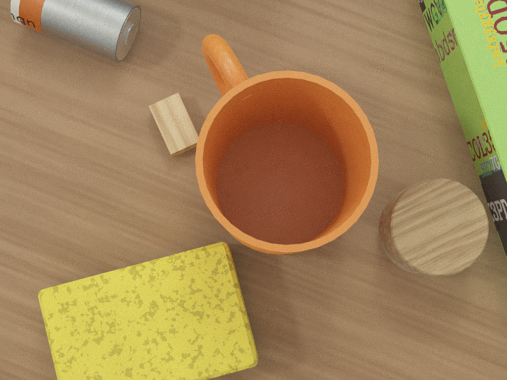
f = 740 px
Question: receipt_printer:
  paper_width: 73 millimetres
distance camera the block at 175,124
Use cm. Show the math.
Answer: Physical size ≈ 3.1 cm
Opposite edges: (163, 99), (186, 150)
Apparent size = √((186 - 163)² + (150 - 99)²) = 56 px
Depth = focal length · physical size / apparent size = 740 · 3.1 / 56 = 41.0 cm
